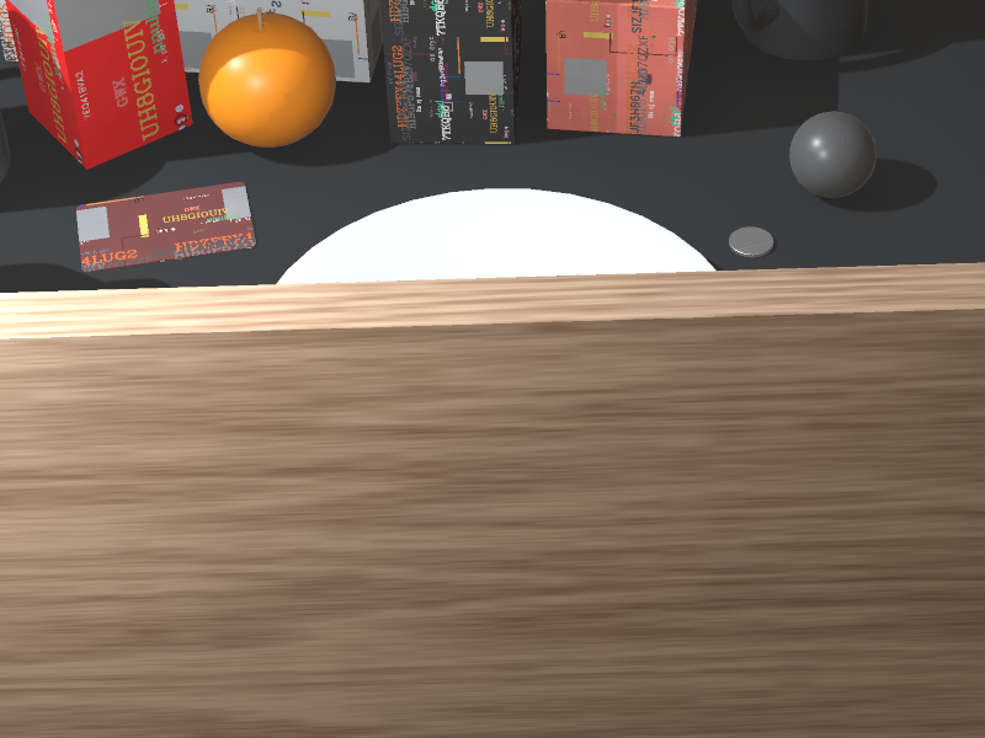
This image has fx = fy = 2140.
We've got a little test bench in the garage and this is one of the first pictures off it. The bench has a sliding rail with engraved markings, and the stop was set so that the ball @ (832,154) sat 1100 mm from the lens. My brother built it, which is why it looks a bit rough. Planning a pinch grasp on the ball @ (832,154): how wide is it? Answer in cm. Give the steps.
Depth = 110.0 cm (given)
Edges: (789, 154), (876, 154)
Apparent size = 876 - 789 = 87 px
Real size = depth * apparent size / focal length = 110.0 * 87 / 2140 = 4.5 cm
